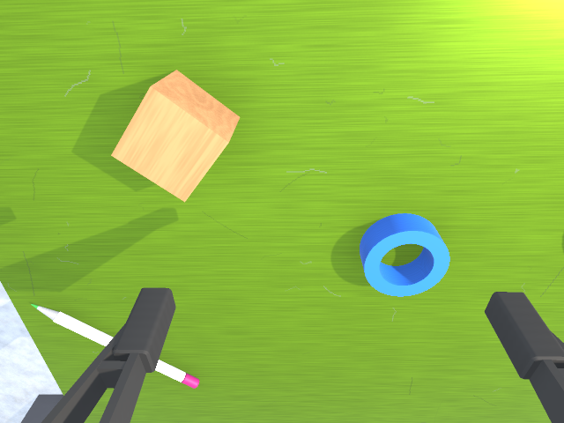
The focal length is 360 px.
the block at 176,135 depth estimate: 159 millimeters
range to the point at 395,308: 262 millimeters
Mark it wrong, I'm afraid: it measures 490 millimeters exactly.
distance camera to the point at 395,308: 490 millimeters
